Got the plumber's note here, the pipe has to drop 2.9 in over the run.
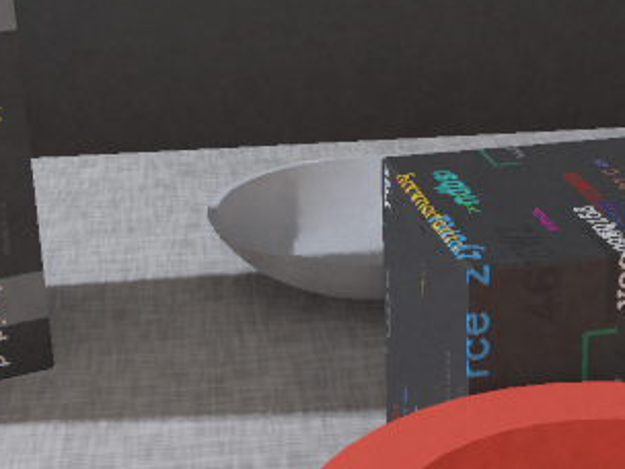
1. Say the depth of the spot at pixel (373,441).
9.9 in
